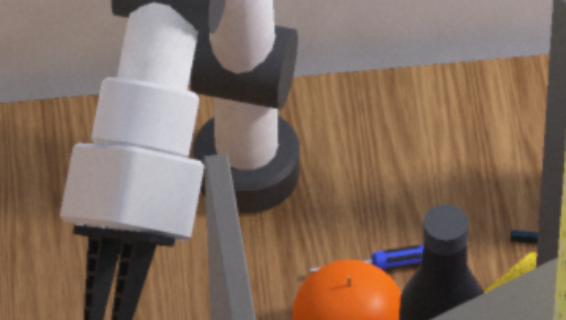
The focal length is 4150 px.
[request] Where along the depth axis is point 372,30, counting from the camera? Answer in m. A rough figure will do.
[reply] 3.1 m
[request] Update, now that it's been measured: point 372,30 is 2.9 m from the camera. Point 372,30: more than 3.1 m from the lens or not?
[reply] no
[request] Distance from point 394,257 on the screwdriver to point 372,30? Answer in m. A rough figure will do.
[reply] 0.2 m
